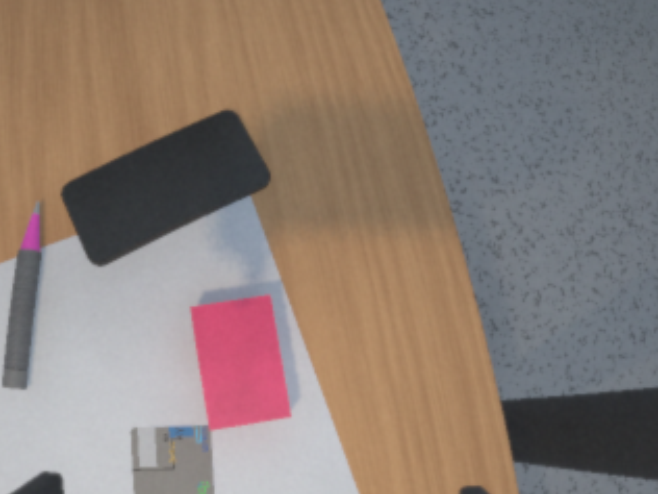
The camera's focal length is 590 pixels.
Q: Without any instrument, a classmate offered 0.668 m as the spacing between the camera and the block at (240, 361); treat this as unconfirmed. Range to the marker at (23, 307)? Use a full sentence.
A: Relative to the camera, the marker at (23, 307) sits at a depth of 0.356 m.
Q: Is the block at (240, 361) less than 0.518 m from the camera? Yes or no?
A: yes
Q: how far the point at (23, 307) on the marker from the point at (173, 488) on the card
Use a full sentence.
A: The direct distance between the point at (23, 307) on the marker and the point at (173, 488) on the card works out to 0.157 m.
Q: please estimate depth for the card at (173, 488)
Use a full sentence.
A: In camera coordinates, the card at (173, 488) has a depth of 0.355 m.
